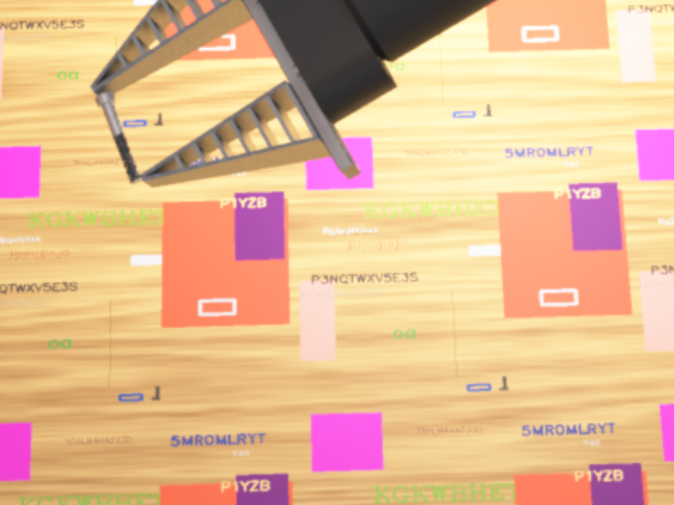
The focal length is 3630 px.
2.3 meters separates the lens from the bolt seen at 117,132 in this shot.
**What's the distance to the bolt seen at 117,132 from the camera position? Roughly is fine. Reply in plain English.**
The stated value is 2.3 meters.

